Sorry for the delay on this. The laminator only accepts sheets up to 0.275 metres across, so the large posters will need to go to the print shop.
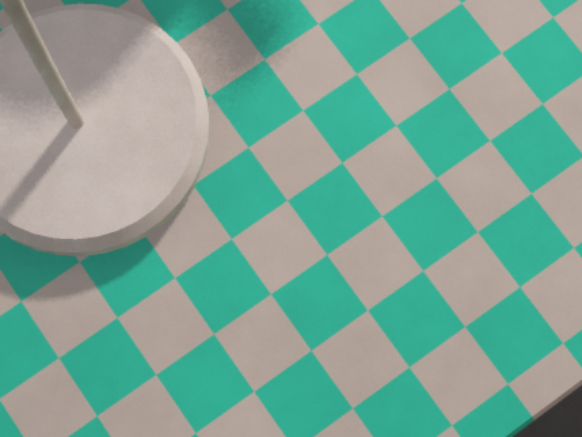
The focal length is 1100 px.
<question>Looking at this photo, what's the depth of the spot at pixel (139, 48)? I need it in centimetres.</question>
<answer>50.5</answer>
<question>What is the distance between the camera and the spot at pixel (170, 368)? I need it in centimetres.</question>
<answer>49</answer>
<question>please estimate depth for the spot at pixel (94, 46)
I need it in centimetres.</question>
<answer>50.5</answer>
